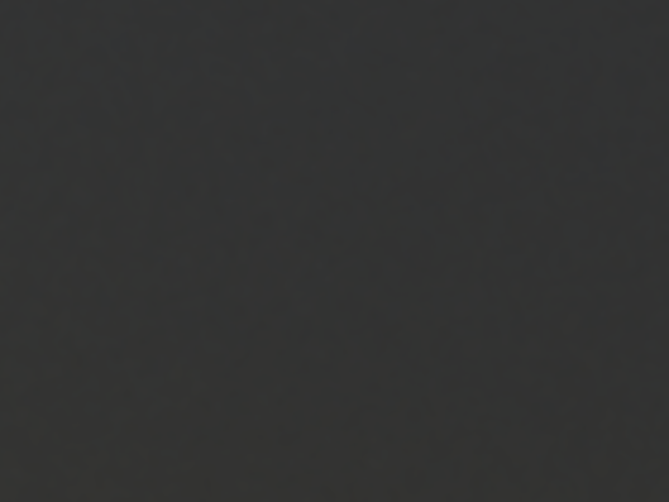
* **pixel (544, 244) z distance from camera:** 1150 millimetres
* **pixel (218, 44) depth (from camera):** 1127 millimetres
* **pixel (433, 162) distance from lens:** 1140 millimetres
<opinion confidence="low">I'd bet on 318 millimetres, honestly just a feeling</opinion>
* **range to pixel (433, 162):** 1140 millimetres
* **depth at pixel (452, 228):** 1147 millimetres
